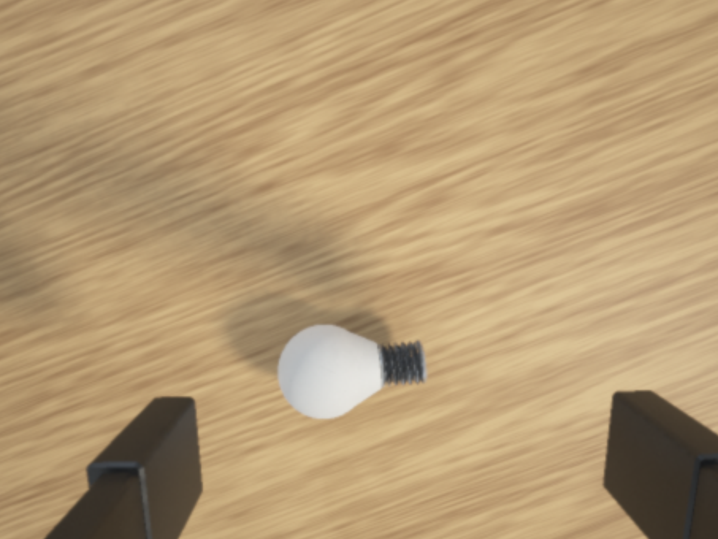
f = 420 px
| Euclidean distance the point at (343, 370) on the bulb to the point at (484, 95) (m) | 0.094 |
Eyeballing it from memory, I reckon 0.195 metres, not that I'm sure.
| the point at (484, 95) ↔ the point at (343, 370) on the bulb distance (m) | 0.094 |
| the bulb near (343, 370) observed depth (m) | 0.12 |
